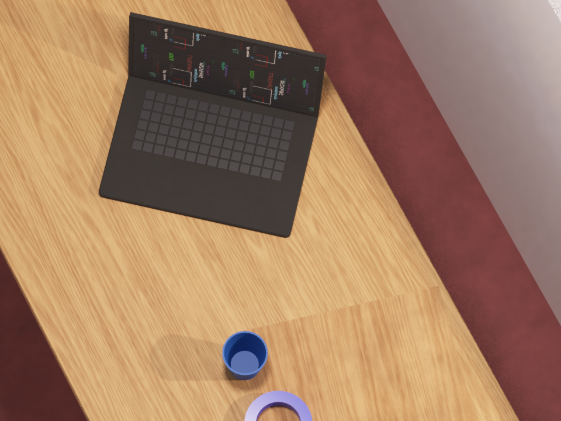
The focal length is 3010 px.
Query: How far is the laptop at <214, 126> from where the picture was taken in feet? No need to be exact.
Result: 17
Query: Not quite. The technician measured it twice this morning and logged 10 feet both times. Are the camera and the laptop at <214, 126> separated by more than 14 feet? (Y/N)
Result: N
